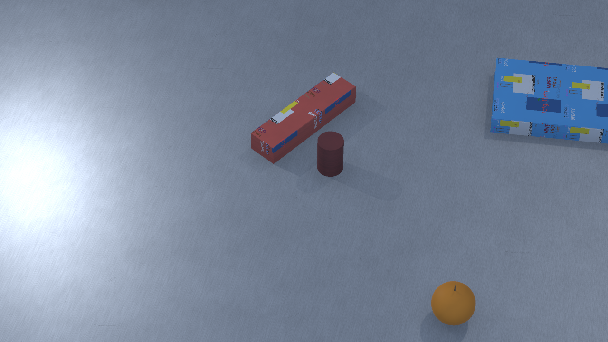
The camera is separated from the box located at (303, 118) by 2.3 metres.
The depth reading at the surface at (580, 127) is 2.3 metres.
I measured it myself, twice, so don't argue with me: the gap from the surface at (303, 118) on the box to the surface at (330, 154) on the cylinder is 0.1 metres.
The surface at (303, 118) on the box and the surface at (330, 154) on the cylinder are 0.1 metres apart.
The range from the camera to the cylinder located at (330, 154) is 2.2 metres.
